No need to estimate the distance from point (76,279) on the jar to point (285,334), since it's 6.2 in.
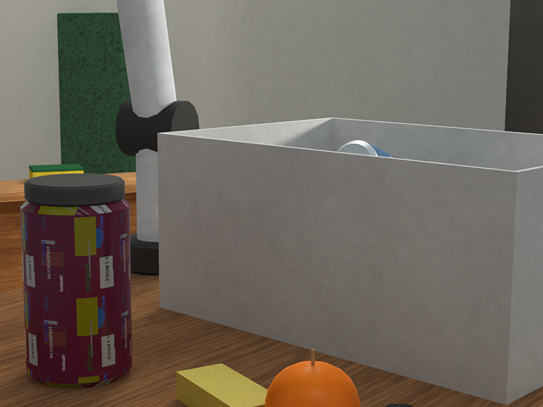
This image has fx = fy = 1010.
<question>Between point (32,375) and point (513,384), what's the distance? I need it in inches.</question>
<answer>10.4 in</answer>
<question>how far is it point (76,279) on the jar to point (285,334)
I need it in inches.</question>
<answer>6.2 in</answer>
